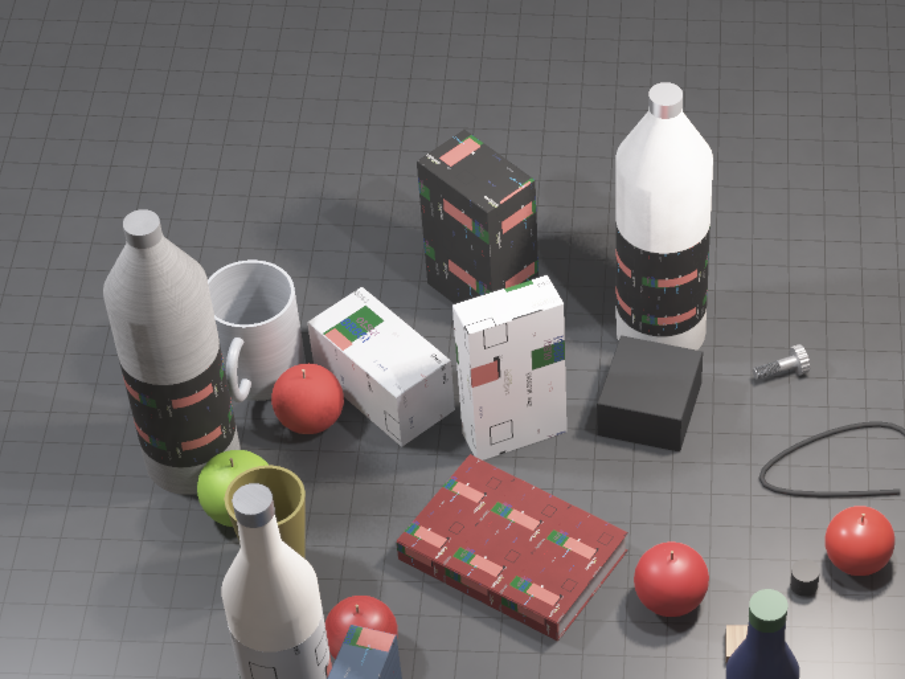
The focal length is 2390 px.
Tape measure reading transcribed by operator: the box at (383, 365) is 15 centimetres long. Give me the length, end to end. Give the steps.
True span ≈ 15.0 cm (your figure)
No estimate is needed, so the answer is 15.0 cm.
